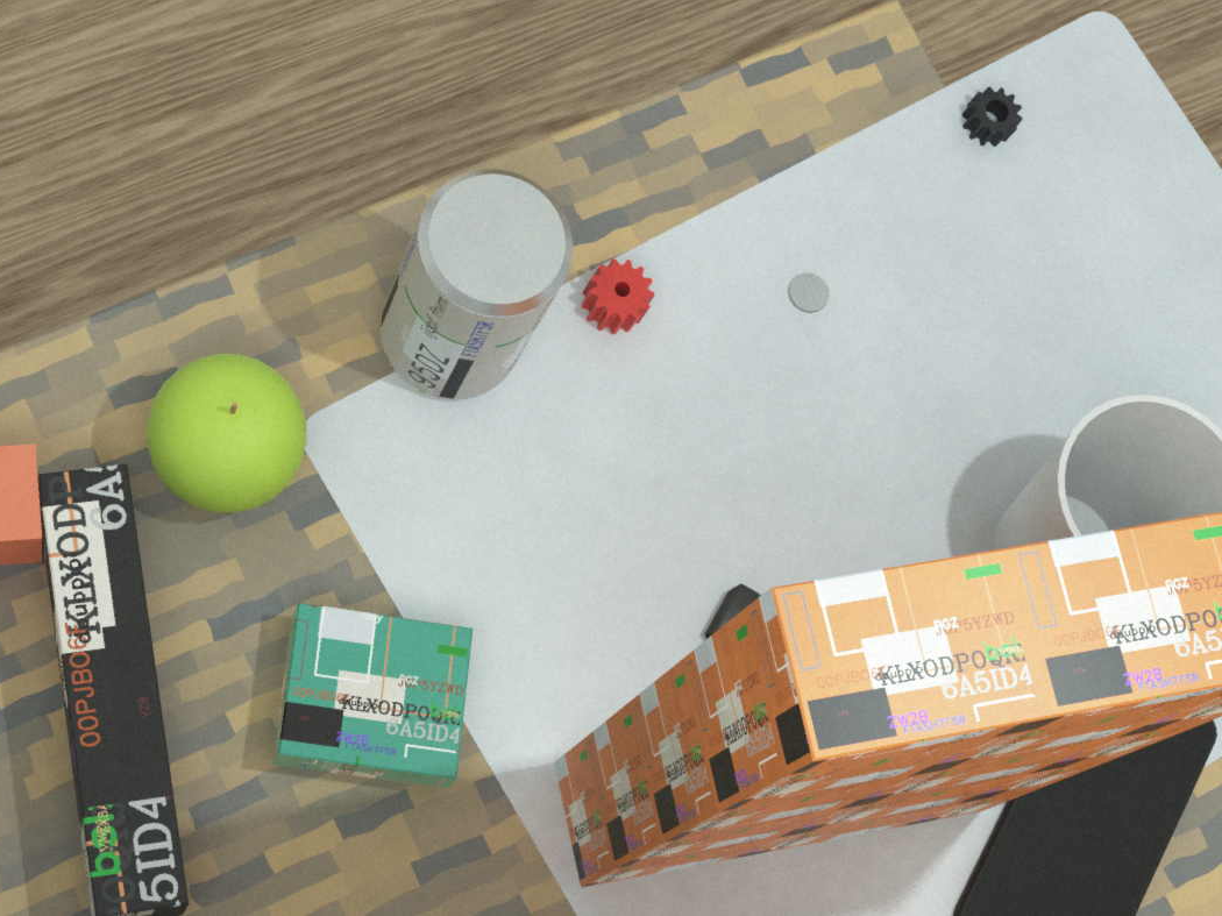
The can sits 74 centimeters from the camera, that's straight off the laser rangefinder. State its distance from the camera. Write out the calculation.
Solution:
Depth = 74.0 cm (from the question)
Answer: 74.0 cm
